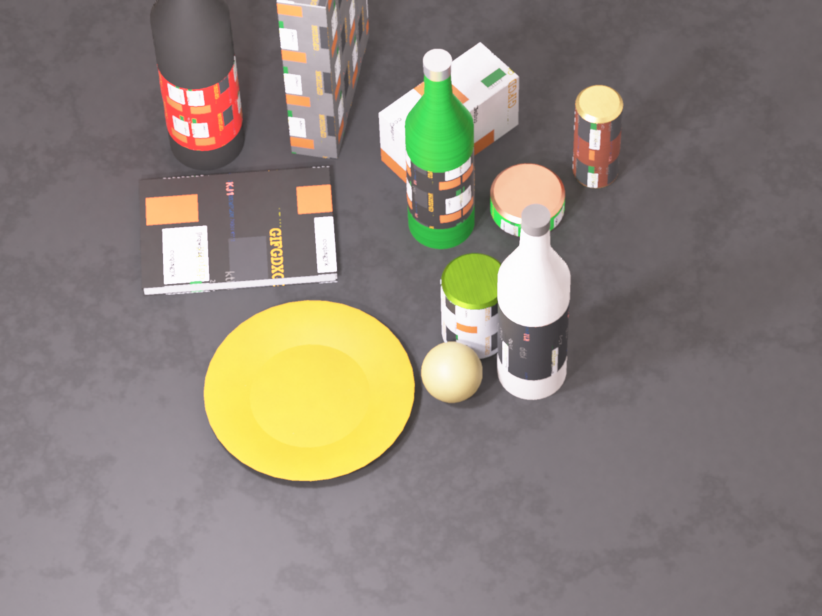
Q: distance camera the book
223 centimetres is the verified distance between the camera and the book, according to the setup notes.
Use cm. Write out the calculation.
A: Depth ≈ 223.0 cm (from the question)
There's nothing to calculate: the depth is 223.0 cm.
